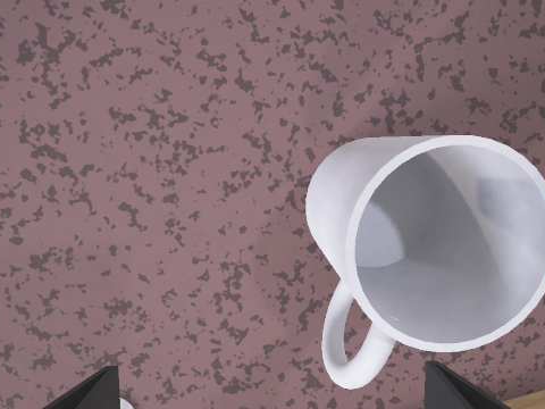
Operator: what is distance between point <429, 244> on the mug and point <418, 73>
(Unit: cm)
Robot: Looks like 8.8cm.
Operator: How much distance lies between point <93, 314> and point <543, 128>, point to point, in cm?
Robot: Straight line: 25.7cm.
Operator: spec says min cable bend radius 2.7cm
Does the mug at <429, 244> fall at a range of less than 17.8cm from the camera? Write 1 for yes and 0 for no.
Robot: 0
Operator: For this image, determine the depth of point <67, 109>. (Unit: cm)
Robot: 21.5cm or so.
